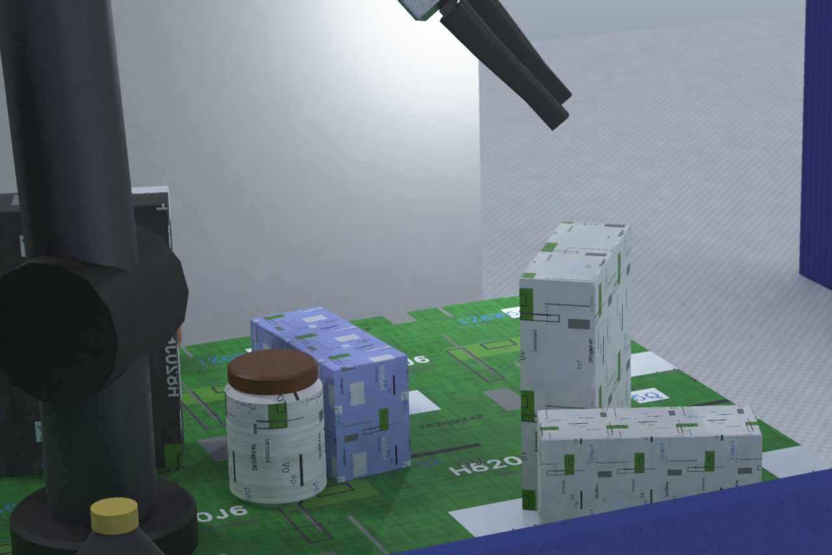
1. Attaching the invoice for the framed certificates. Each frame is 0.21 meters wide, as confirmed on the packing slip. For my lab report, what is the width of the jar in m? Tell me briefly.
Around 0.08 meters, I'd say.
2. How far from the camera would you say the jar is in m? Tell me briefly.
Looks like 1.75 meters.
